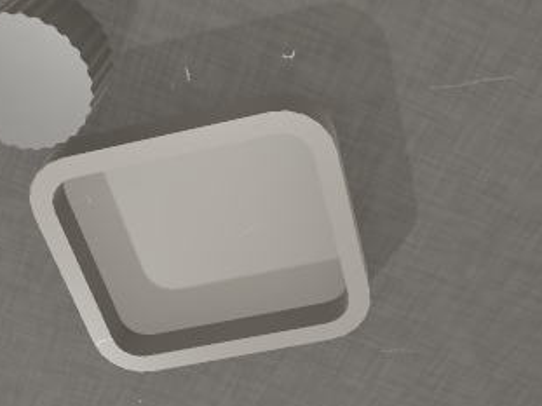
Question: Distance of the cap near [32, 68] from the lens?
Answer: About 247 mm.

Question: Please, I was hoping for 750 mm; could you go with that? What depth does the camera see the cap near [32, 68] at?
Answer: Roughly 247 mm from the viewpoint.

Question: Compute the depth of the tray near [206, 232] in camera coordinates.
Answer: About 302 mm from the camera.

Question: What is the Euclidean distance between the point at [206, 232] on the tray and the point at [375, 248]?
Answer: I'd say 66 mm.

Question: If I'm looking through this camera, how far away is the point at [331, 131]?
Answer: Estimated at 273 mm.

